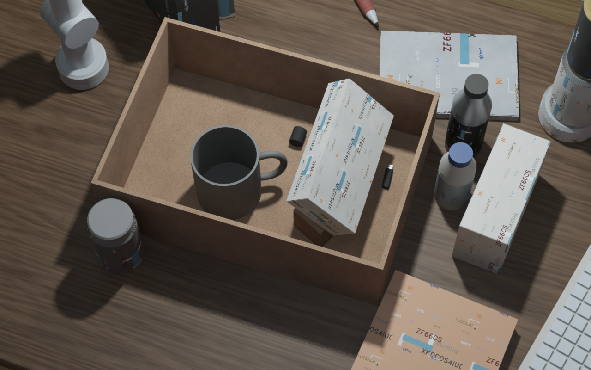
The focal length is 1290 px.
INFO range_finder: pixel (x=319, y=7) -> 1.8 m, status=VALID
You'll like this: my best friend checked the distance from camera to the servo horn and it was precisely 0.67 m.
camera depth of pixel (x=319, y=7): 1.8 m
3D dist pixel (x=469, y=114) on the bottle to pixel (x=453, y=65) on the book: 0.17 m
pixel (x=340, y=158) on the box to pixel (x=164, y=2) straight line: 0.34 m
